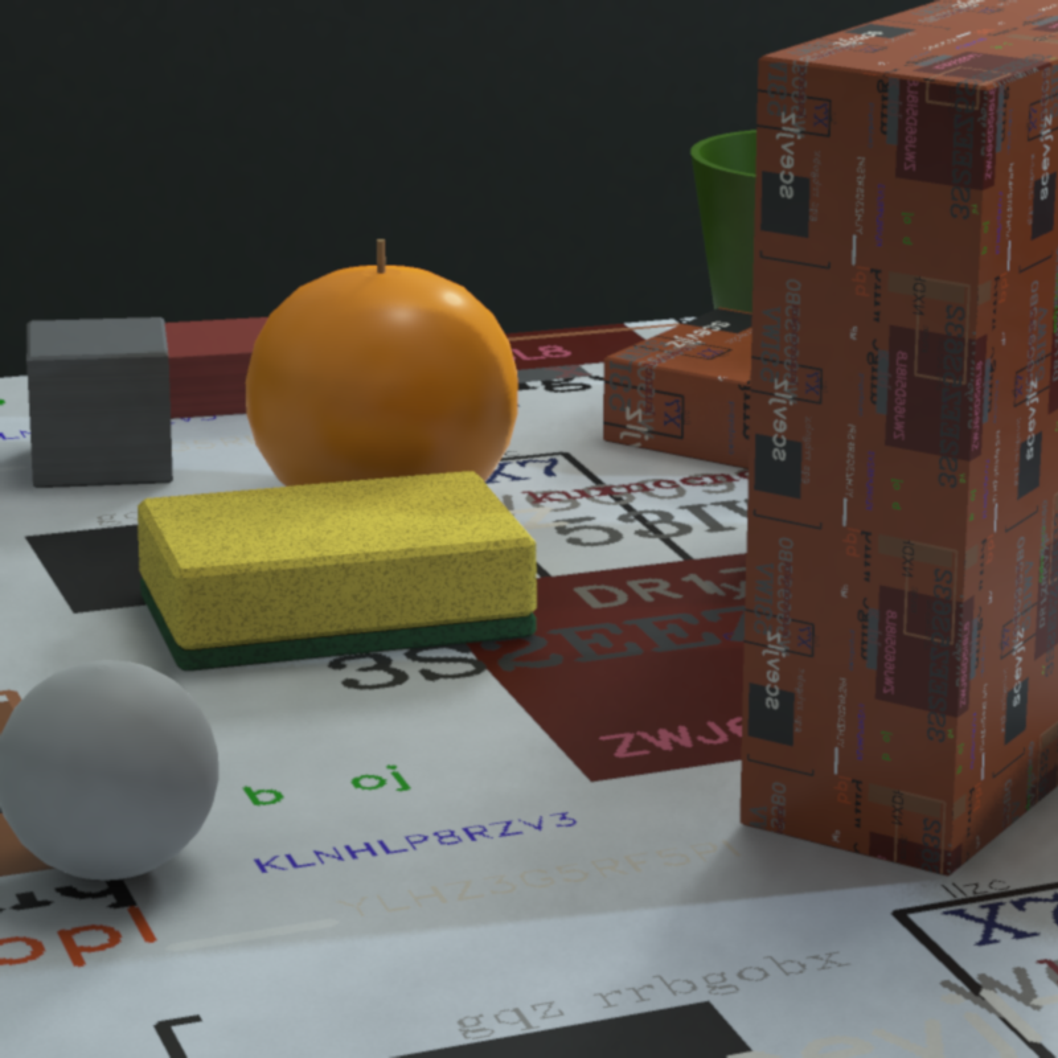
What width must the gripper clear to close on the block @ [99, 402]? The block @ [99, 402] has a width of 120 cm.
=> That 120 cm doesn't fit this picture. I'd estimate 4.3 cm.
